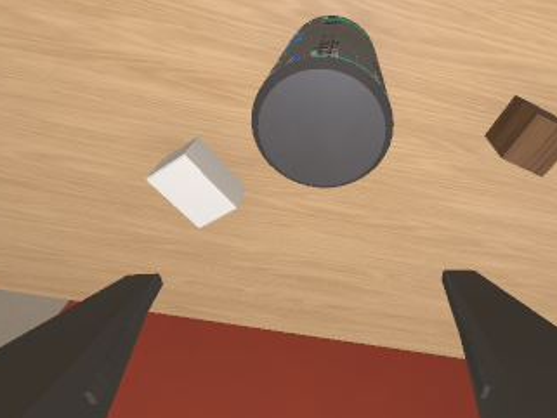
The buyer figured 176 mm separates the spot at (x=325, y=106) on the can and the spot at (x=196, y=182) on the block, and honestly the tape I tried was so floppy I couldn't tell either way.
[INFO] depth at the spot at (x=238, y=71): 270 mm.
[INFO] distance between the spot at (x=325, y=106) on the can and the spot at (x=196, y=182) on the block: 173 mm.
